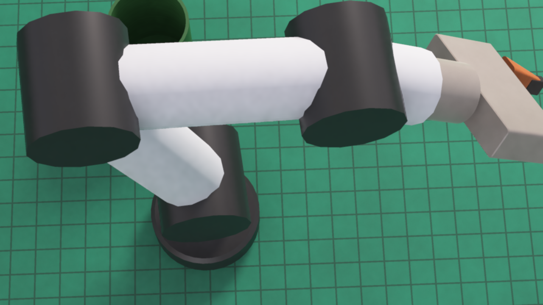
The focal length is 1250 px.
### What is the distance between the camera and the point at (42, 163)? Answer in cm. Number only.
88.2

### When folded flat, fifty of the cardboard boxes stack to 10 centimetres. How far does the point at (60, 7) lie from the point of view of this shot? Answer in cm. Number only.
130.1

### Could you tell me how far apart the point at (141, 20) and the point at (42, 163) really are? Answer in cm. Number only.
39.3

